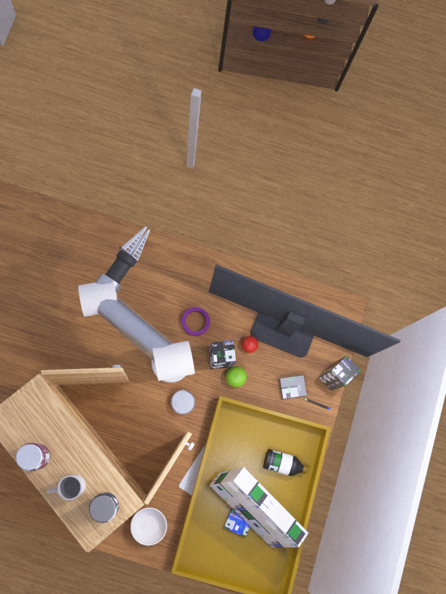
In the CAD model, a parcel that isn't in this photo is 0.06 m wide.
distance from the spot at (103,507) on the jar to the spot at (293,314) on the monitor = 0.85 m
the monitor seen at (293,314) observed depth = 2.39 m
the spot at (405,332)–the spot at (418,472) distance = 0.79 m
